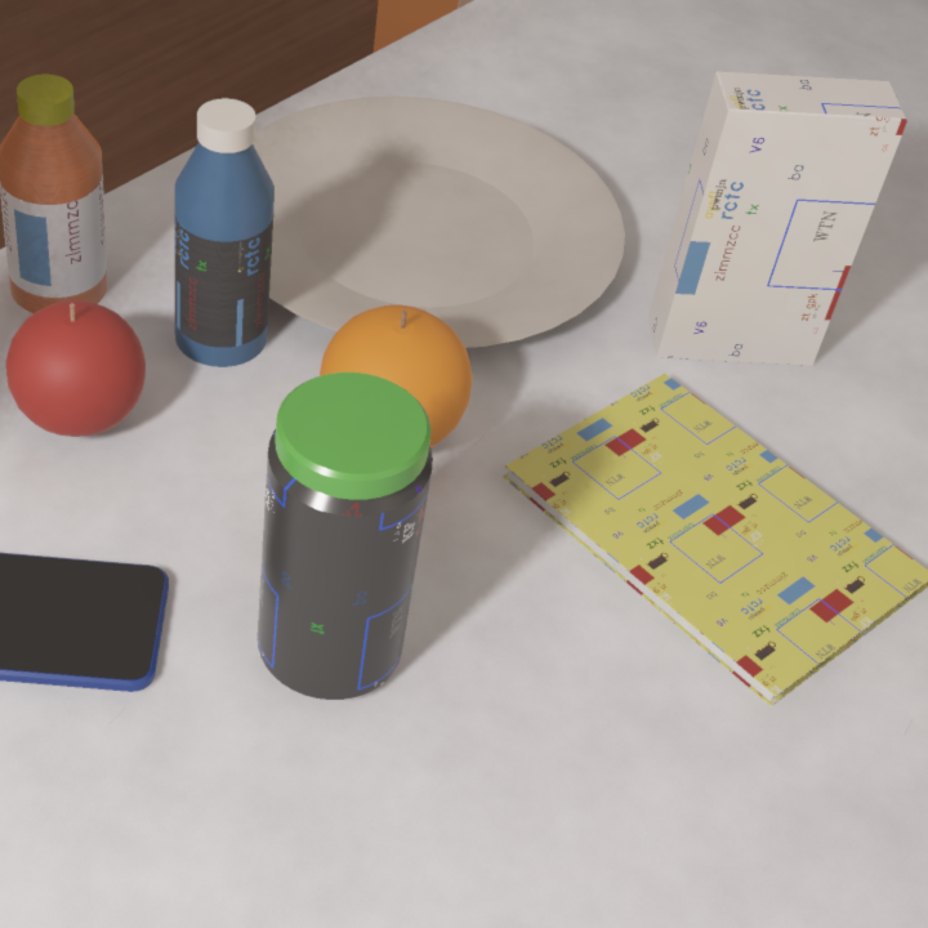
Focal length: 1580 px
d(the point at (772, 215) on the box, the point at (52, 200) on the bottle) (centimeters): 39.3
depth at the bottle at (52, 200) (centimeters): 86.4
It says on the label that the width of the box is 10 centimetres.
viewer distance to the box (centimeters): 85.2
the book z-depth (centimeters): 81.9
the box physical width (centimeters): 10
